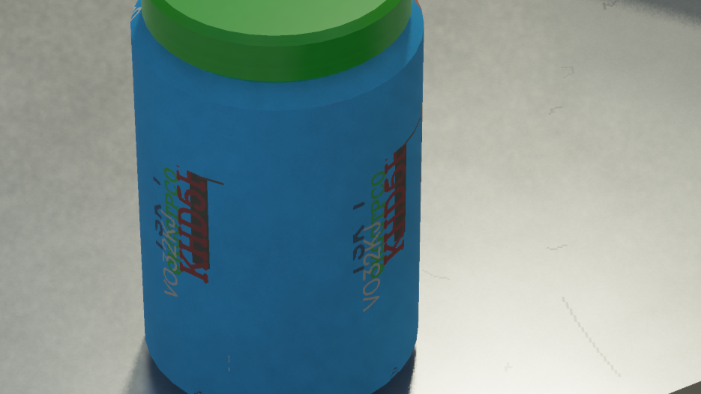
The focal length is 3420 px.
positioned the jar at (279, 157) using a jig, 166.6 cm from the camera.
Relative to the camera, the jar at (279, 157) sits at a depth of 166.6 cm.
